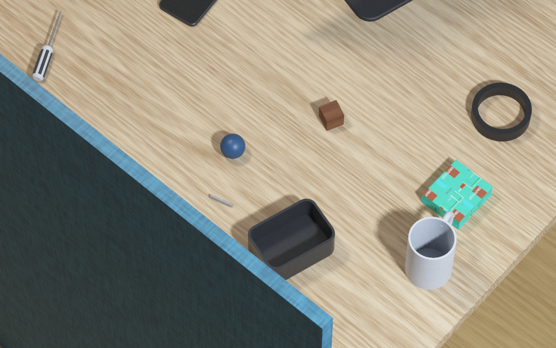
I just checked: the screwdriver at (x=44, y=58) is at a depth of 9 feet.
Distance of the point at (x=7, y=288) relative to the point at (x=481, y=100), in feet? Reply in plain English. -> I get 2 feet.
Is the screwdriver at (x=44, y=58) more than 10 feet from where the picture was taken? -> nope
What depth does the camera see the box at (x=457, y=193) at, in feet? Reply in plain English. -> The depth is 9 feet.
